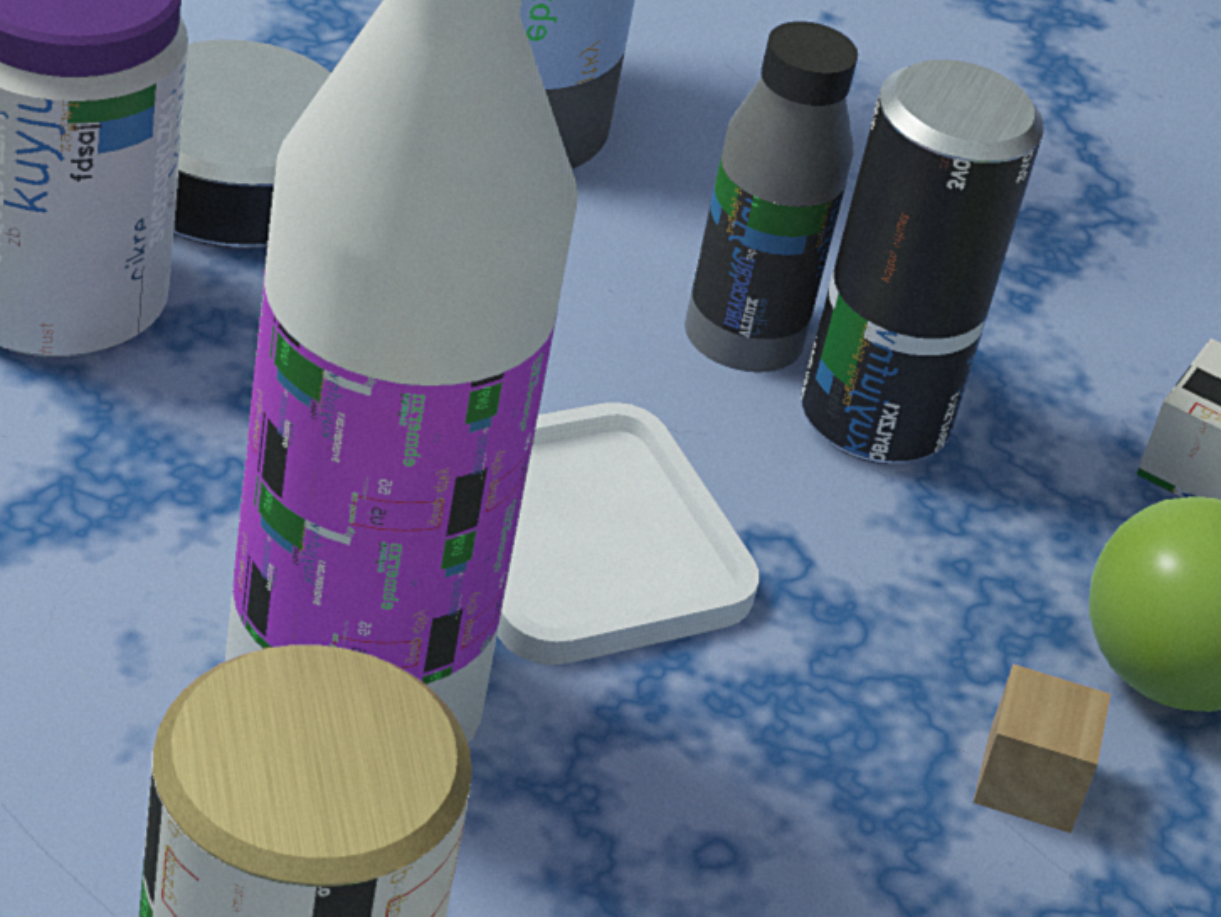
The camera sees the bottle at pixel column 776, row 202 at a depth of 0.925 m.
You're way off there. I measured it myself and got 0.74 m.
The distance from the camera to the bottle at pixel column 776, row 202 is 0.74 m.
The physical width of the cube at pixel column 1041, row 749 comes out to 0.026 m.
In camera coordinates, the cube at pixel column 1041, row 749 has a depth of 0.649 m.
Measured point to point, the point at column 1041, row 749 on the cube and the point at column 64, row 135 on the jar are 0.276 m apart.
